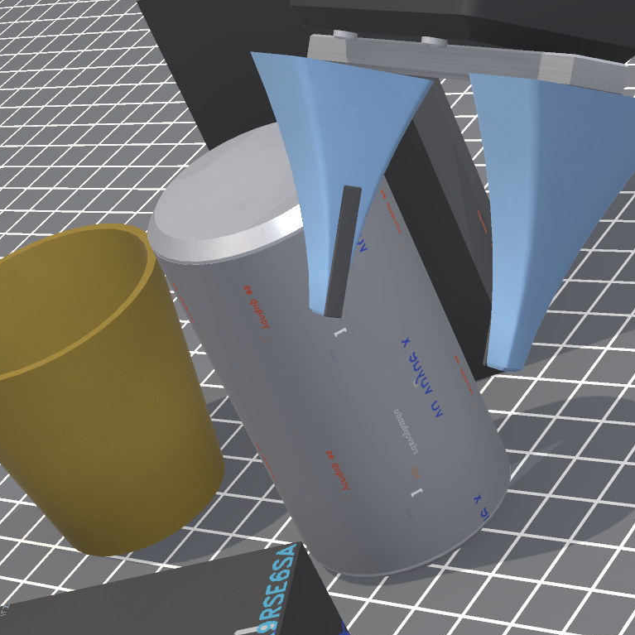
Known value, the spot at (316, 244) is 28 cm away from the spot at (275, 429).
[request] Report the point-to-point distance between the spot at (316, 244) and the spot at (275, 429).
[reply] 28 cm
